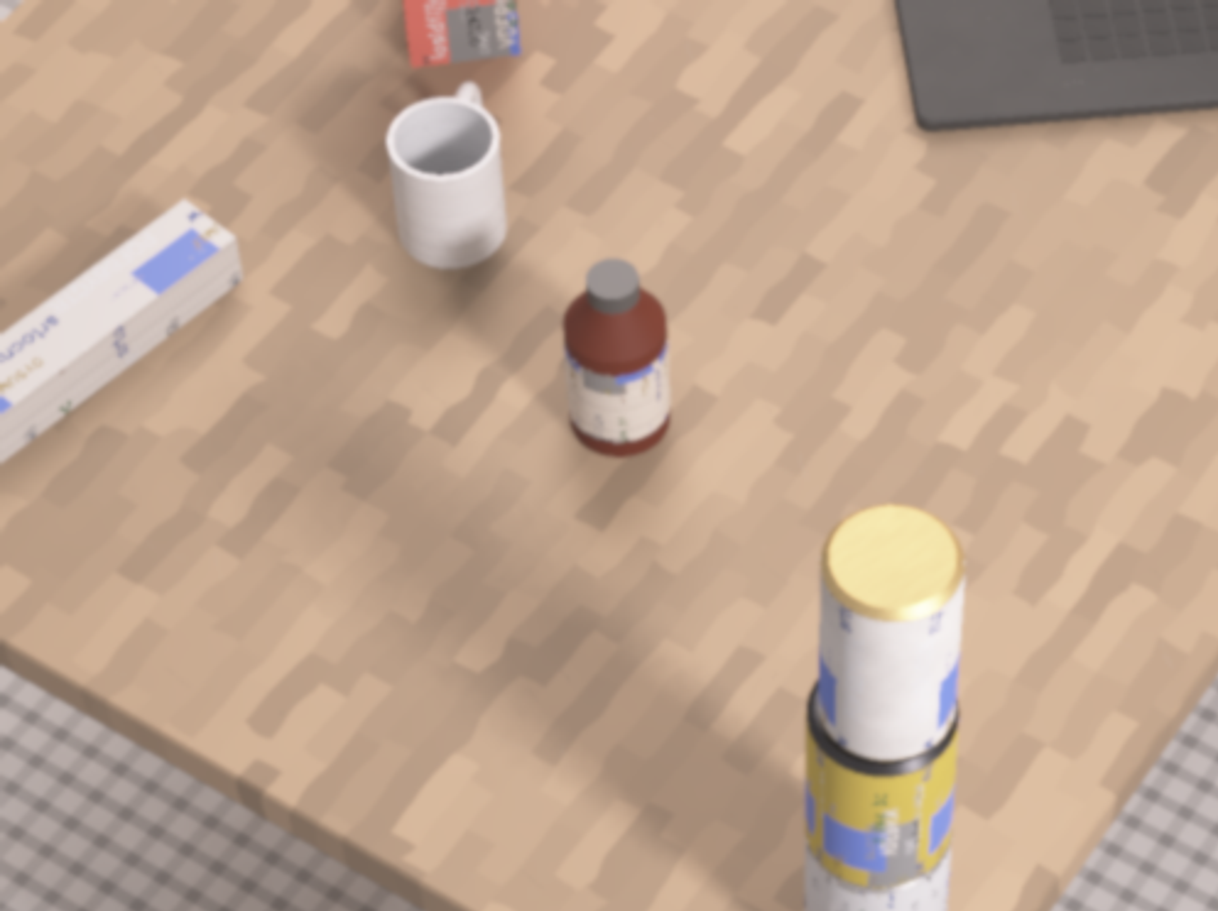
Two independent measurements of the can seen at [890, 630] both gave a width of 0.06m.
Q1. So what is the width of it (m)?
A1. 0.06

